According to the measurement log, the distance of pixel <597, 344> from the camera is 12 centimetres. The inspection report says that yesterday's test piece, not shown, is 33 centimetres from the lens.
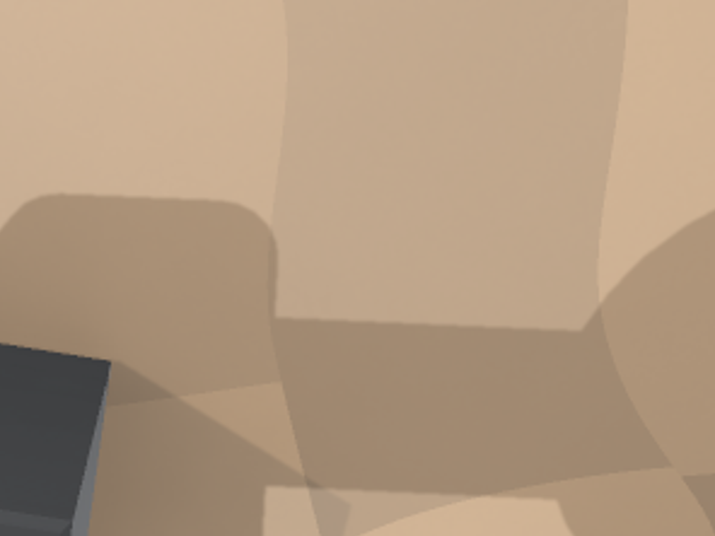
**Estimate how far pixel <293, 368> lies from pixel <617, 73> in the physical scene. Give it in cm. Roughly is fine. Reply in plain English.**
It comes to 4 centimetres.

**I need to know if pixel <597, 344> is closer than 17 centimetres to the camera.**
Yes.

